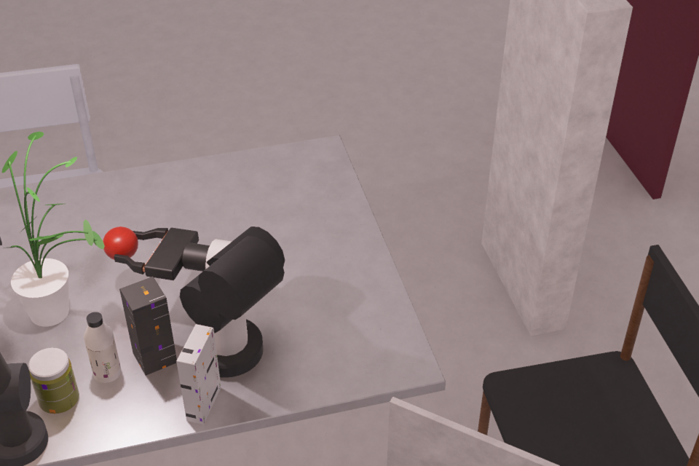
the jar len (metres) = 0.13
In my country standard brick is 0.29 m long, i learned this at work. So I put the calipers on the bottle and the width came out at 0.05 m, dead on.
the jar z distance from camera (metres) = 1.75
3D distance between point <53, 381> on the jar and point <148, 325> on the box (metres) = 0.19
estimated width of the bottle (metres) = 0.05
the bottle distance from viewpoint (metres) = 1.8
